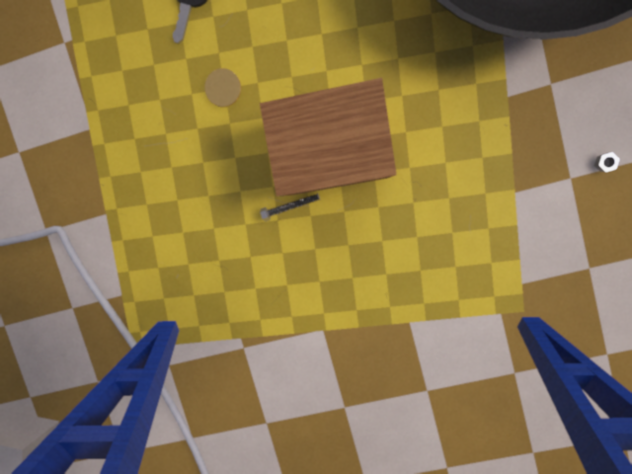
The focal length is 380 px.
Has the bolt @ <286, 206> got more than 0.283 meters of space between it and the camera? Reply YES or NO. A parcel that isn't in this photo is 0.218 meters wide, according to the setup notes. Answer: NO
